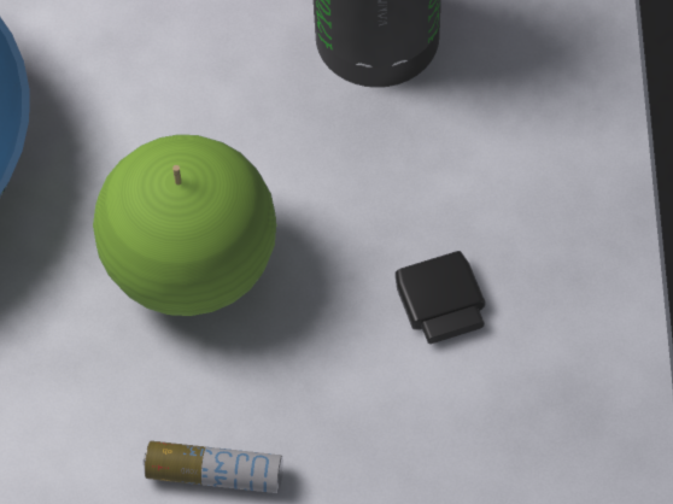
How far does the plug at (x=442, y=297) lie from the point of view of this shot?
36.9 inches, roughly.
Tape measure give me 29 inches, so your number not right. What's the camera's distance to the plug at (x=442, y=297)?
The stated value is 29 inches.
